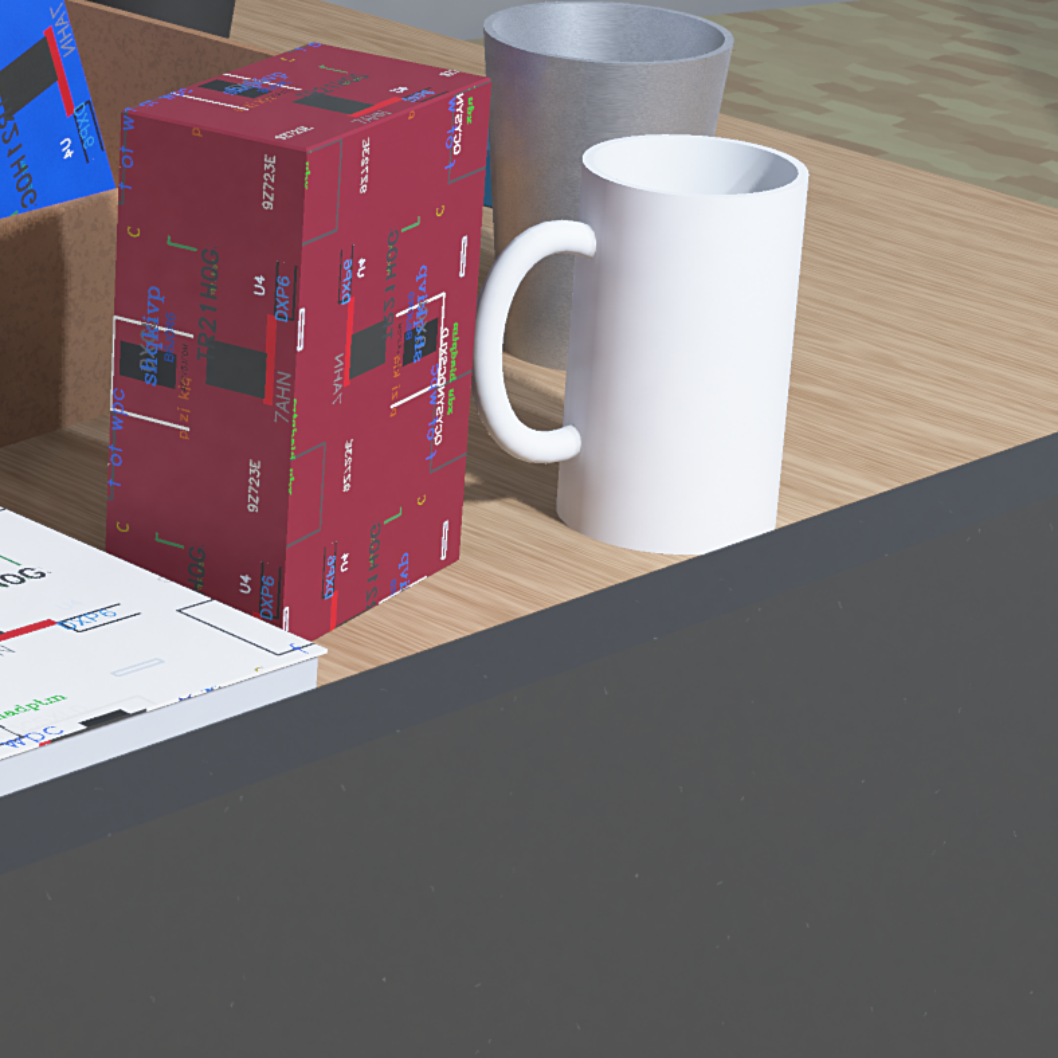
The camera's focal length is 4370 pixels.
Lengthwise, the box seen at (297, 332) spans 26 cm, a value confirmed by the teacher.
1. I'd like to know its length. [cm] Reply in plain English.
The true length of the box seen at (297, 332), not its pixel size, is 26 cm.
